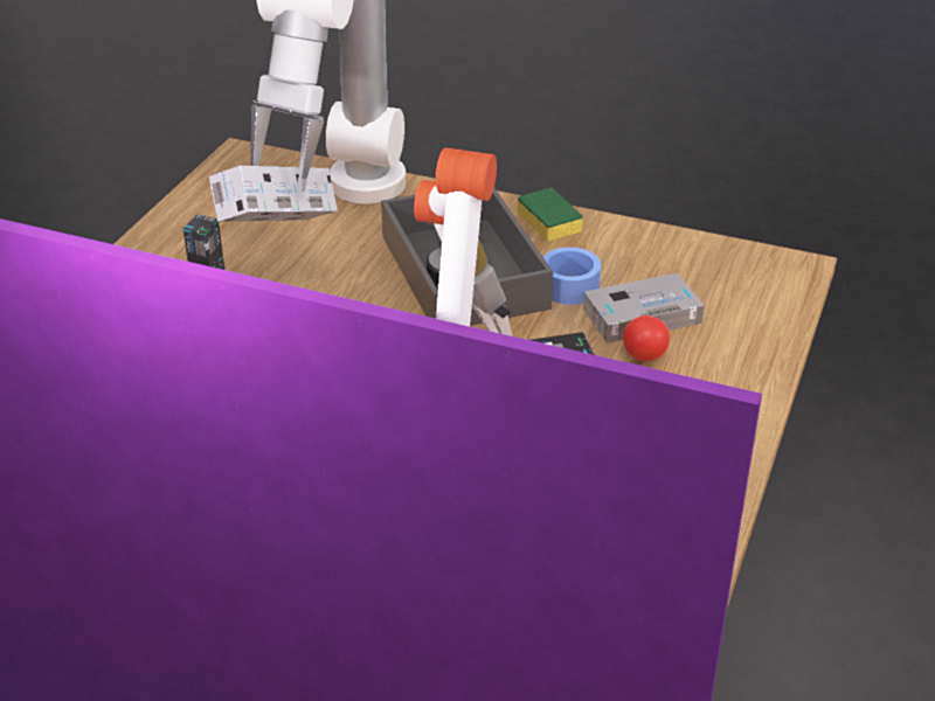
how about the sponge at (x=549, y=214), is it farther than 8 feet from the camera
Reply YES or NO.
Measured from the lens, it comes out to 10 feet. YES
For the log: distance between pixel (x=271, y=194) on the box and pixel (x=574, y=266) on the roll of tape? 2 feet
